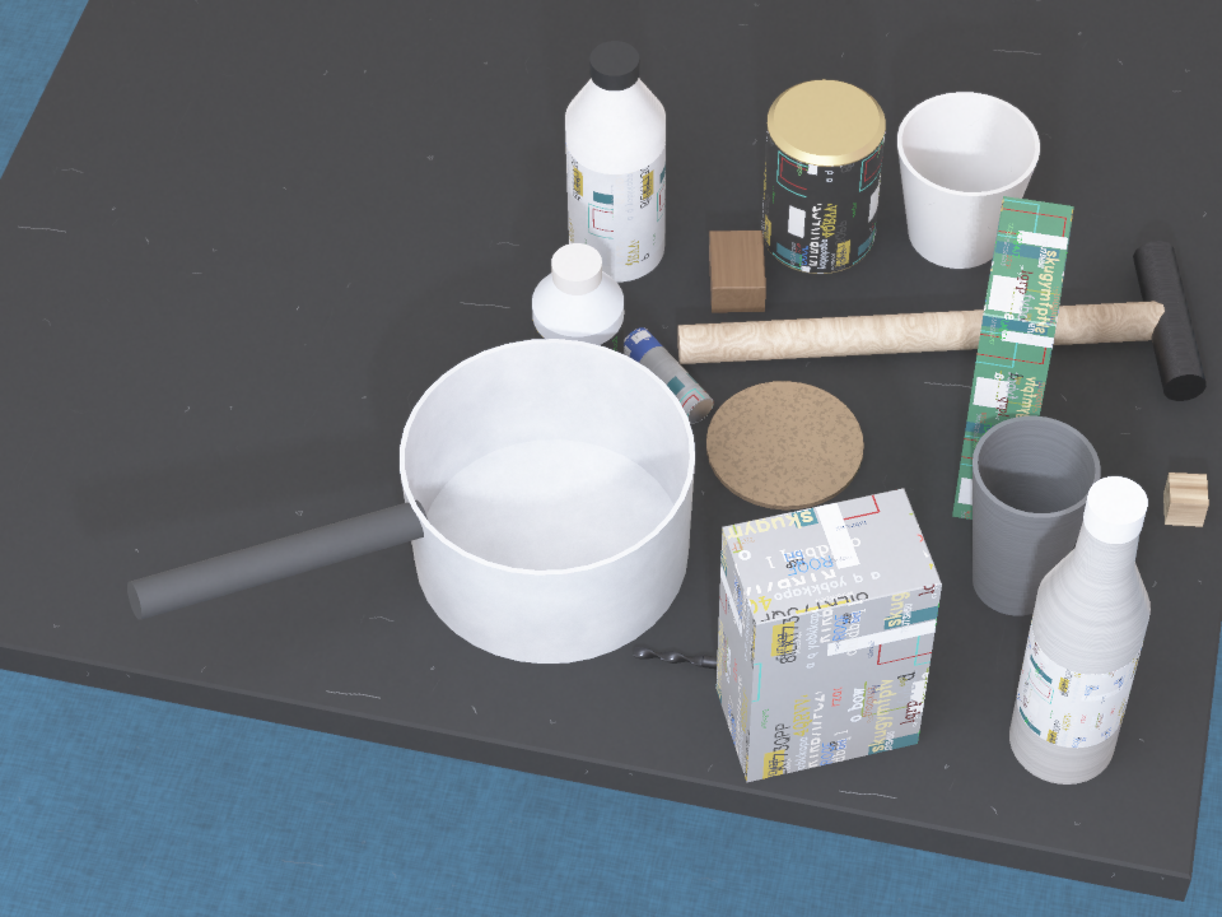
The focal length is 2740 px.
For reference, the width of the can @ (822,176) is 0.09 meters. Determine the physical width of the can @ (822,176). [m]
You said it's 0.09 meters.

